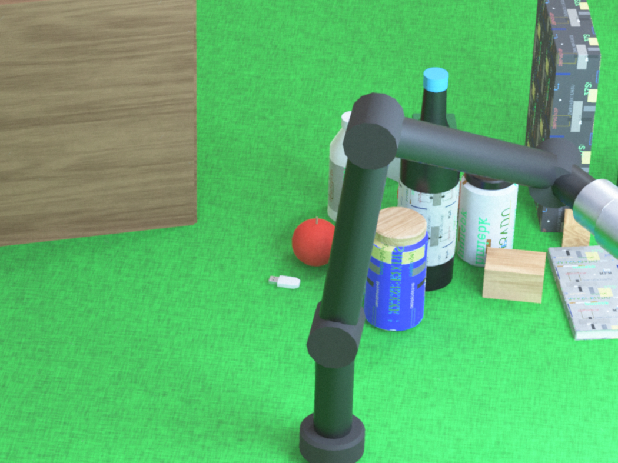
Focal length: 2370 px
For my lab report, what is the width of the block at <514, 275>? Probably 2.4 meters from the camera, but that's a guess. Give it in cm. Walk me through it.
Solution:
Depth ~ 300.6 cm
Edges: (484, 271), (543, 277)
Size in pixels = sqrt((543 - 484)**2 + (277 - 271)**2) = 59 px
Actual size = depth * size in pixels / focal length = 300.6 * 59 / 2370 = 7.5 cm
